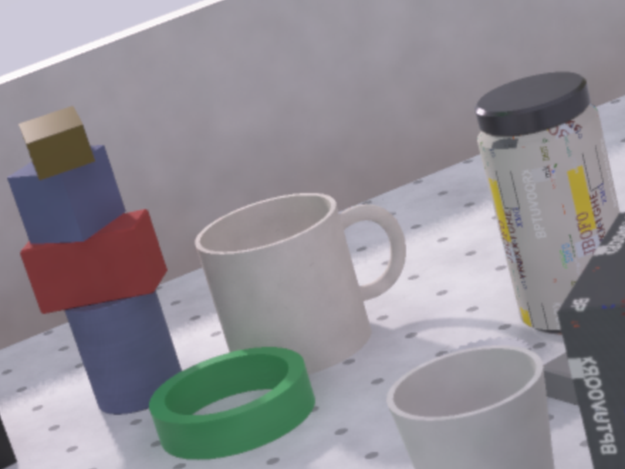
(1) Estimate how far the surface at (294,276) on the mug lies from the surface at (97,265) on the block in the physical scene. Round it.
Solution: 12 cm
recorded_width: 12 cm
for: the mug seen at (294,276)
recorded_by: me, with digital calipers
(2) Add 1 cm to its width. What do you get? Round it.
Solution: 13 cm
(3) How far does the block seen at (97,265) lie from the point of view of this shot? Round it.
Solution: 109 cm
